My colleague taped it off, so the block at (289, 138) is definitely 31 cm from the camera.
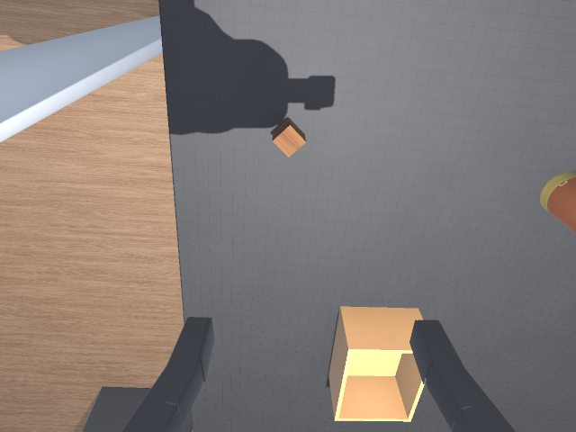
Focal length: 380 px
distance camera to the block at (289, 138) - 31 cm
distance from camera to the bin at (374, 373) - 49 cm
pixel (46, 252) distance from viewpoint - 121 cm
